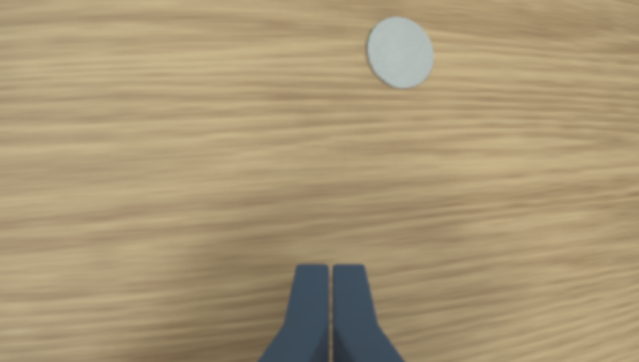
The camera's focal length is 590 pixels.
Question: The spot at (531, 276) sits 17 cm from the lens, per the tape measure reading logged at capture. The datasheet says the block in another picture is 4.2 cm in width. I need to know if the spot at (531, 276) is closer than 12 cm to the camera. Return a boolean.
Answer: false

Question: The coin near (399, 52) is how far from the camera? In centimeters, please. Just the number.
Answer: 15.6

